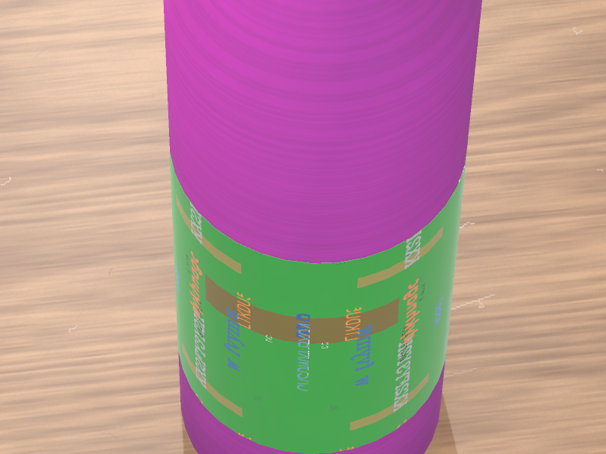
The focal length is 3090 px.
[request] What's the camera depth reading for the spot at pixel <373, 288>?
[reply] 35.6 inches
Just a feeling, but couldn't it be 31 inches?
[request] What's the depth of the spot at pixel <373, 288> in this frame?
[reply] 35.6 inches
